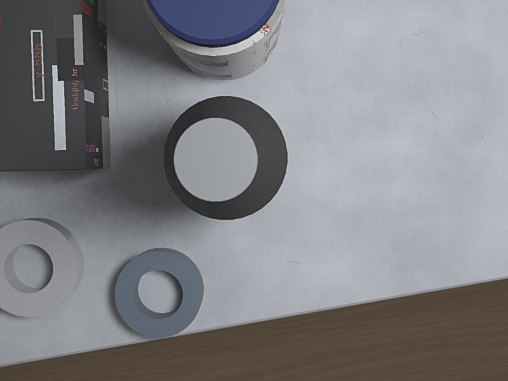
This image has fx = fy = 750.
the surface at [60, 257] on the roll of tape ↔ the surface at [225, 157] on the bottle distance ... 25 centimeters
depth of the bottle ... 27 centimeters
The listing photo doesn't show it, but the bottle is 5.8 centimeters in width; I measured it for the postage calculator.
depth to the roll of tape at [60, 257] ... 48.2 centimeters
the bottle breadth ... 5.8 centimeters
